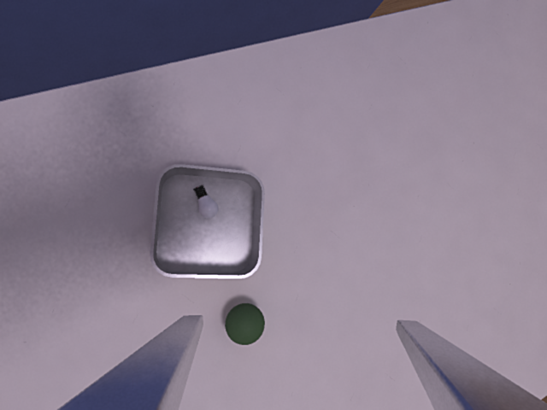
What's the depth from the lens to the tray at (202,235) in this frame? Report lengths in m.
0.345
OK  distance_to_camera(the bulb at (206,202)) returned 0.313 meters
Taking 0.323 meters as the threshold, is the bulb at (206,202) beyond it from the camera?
no
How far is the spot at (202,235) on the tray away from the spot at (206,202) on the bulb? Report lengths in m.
0.035
